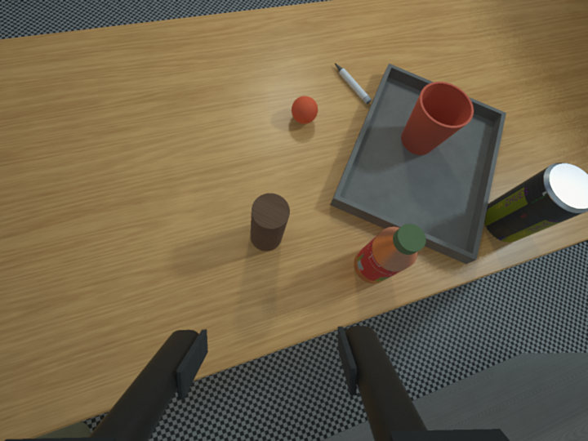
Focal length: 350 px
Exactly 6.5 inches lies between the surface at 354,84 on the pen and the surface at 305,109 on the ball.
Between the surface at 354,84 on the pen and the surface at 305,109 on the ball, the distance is 6.5 inches.
